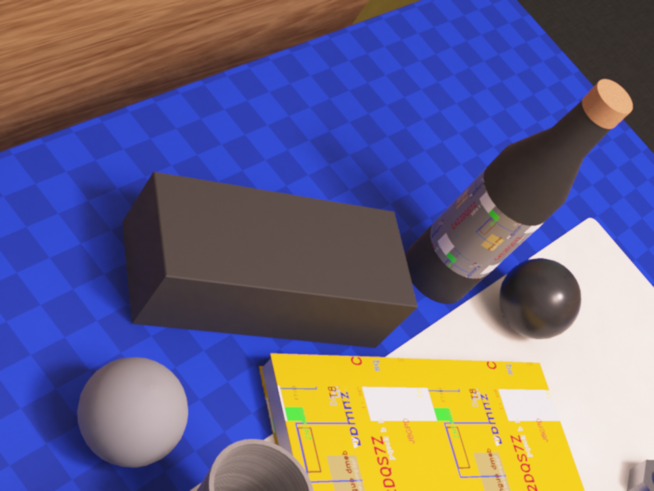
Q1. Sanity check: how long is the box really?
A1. 206 mm

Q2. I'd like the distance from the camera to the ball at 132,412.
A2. 678 mm

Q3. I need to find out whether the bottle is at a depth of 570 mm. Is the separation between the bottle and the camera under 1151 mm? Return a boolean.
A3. true

